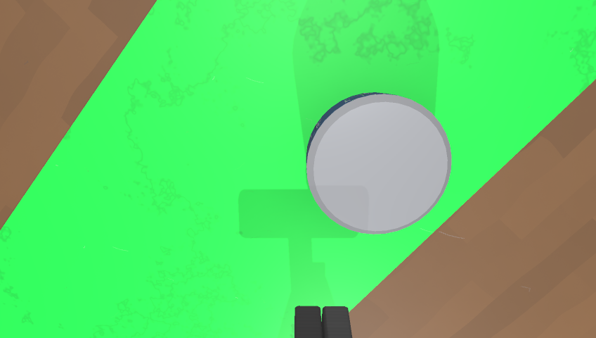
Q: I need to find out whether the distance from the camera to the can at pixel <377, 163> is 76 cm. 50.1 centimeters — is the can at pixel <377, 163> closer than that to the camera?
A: yes
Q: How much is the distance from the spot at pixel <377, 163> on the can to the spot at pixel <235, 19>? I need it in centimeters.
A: roughly 12.3 centimeters
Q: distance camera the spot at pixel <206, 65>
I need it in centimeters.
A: roughly 21.6 centimeters
